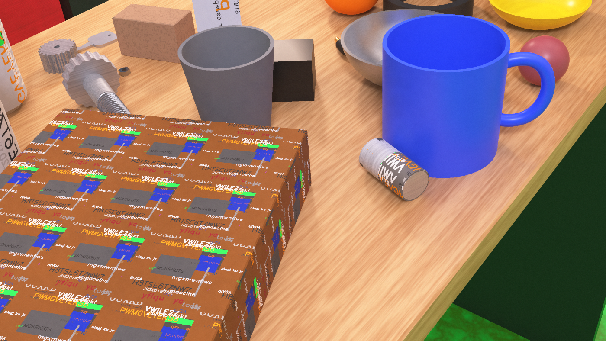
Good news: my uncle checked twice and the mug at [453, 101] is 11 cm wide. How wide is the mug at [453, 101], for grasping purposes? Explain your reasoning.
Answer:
Actual span = 11.0 cm (your figure)
So the width is 11.0 cm.
